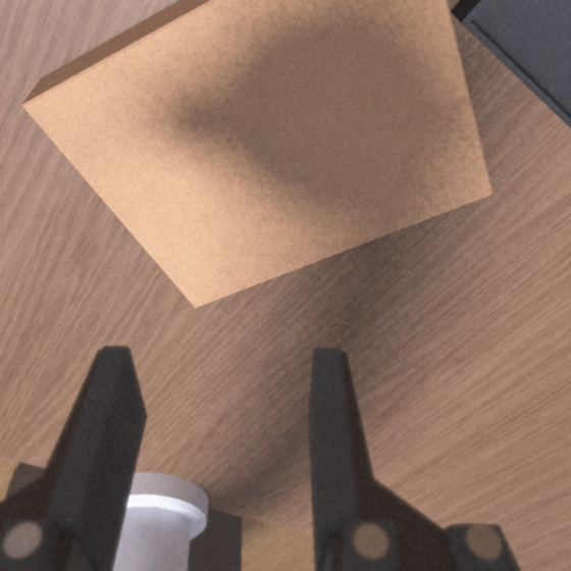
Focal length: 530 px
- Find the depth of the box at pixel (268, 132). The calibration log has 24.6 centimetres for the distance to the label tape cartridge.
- The camera is 19 centimetres from the box at pixel (268, 132).
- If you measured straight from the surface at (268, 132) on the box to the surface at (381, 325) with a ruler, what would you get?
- ~14.6 centimetres
